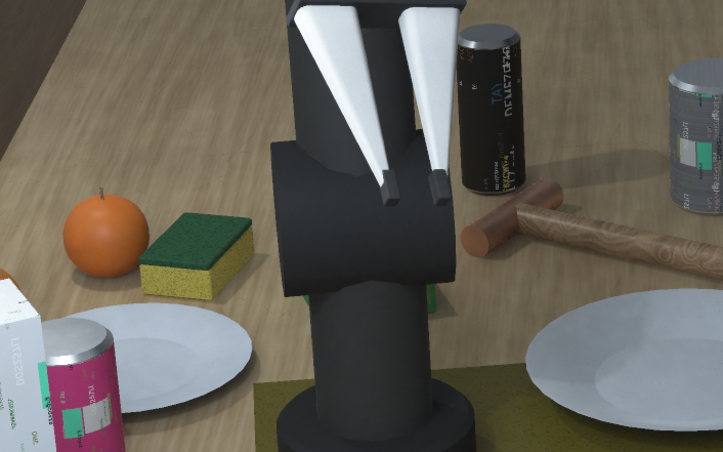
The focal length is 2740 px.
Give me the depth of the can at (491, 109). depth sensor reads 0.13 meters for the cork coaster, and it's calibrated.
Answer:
2.23 meters.
